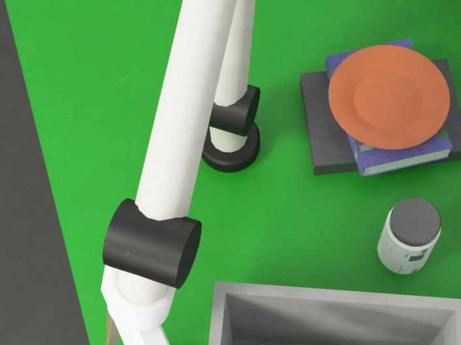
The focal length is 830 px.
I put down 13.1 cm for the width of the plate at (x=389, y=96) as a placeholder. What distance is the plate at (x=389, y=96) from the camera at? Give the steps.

True size ≈ 18.2 cm
Opposite edges: (328, 96), (449, 96)
Size in pixels = 449 − 328 = 121 px
Depth = focal length × true size / size in pixels = 830 × 18.2 / 121 = 124.8 cm
